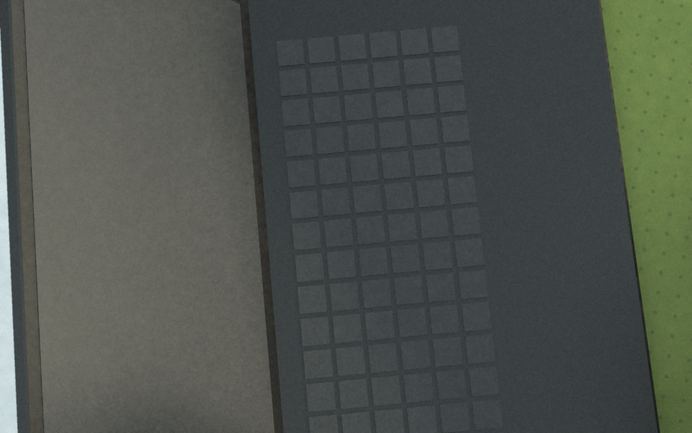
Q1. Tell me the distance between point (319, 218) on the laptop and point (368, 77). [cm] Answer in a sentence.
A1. Going straight from point (319, 218) on the laptop to point (368, 77) covers 9.3cm.

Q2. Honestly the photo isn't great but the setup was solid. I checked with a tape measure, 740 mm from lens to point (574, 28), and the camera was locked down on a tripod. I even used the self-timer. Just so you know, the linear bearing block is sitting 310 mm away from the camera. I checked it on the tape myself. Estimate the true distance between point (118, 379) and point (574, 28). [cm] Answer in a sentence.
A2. The 3D distance between point (118, 379) and point (574, 28) comes to 33.1cm.

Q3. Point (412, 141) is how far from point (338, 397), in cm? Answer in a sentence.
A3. The segment joining point (338, 397) and point (412, 141) has a length of 14.7cm.

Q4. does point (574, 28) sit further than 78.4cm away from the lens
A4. No

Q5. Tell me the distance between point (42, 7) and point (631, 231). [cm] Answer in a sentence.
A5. The direct distance between point (42, 7) and point (631, 231) works out to 33.8cm.

